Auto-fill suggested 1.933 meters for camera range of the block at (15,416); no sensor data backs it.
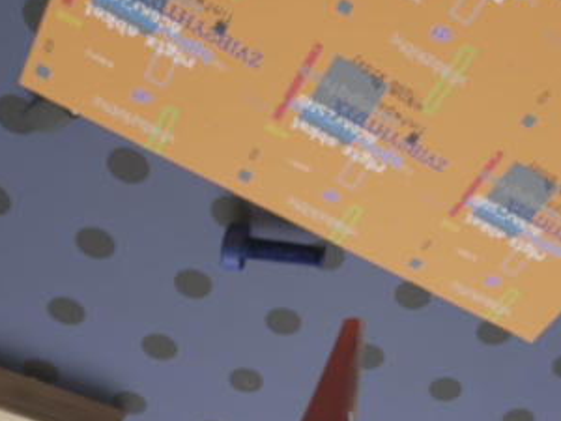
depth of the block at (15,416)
~0.395 meters

